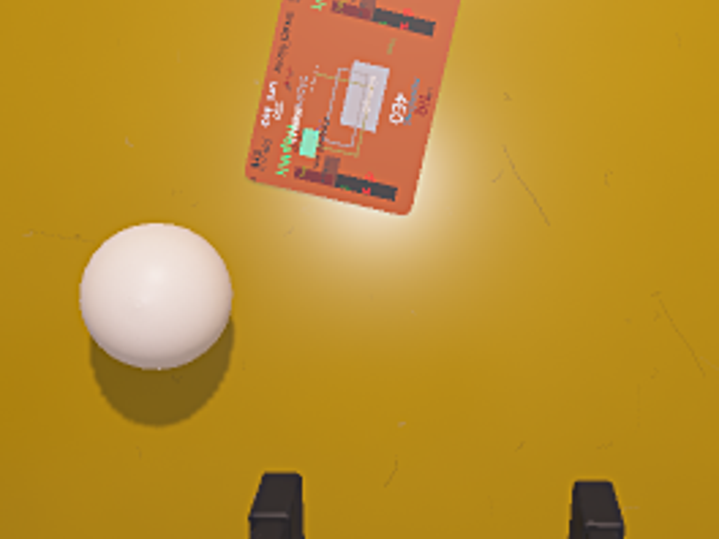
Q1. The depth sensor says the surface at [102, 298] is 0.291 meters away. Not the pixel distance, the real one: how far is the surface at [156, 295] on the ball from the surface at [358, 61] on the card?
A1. approximately 0.111 meters

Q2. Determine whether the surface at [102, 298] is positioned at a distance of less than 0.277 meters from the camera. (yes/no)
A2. no

